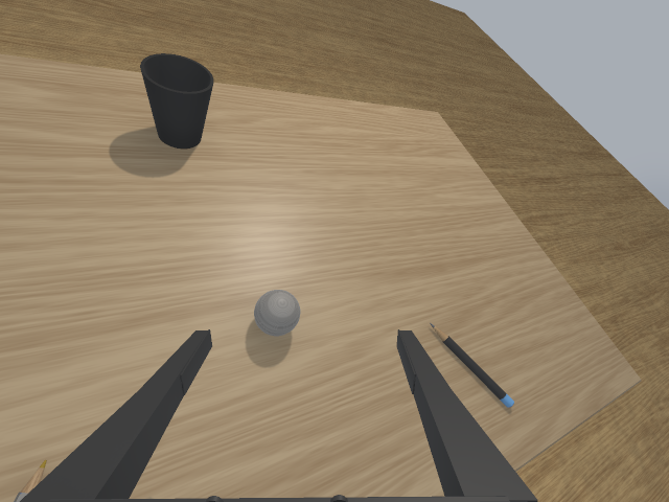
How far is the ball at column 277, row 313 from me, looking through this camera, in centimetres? Looks like 26.2cm.
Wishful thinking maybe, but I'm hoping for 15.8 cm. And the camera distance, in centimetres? Close to 26.2cm.
